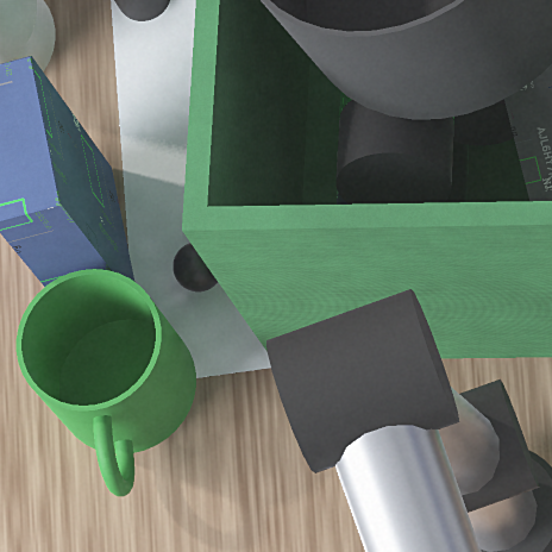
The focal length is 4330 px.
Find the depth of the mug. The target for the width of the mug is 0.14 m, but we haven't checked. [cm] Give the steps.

Physical span ≈ 10.9 cm
Edge pixels: (47, 286), (164, 439)
Apparent span = sqrt((164 - 47)^2 + (439 - 286)^2) = 193 px
Depth = focal length * physical span / apparent span = 4330 * 10.9 / 193 = 244.5 cm
